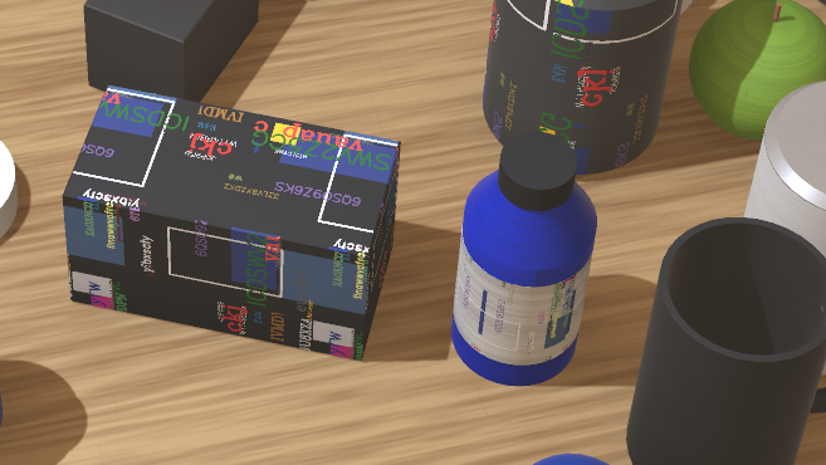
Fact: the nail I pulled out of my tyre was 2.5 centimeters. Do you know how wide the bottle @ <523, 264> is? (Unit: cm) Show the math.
Distance from the camera ≈ 92.7 cm
Endpoints: (460, 251), (589, 266)
Apparent span = sqrt((589 - 460)^2 + (266 - 251)^2) = 130 px
Focal length ≈ 2320 px
Actual span = distance from the camera * apparent span / focal length = 92.7 * 130 / 2320 = 5.2 cm
